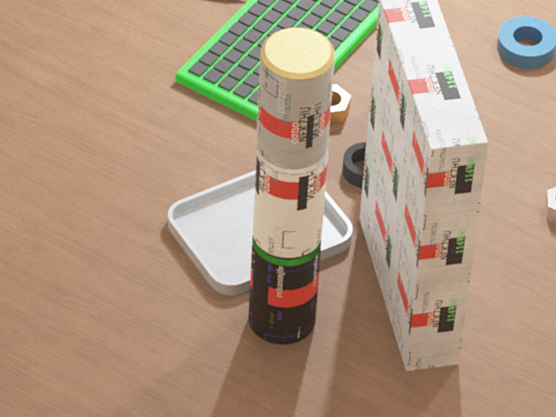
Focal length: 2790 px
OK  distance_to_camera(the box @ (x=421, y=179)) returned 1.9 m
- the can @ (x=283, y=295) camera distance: 2 m.
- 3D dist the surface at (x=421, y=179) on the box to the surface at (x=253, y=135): 0.31 m.
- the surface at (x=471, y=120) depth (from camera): 1.88 m.
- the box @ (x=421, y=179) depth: 1.9 m.
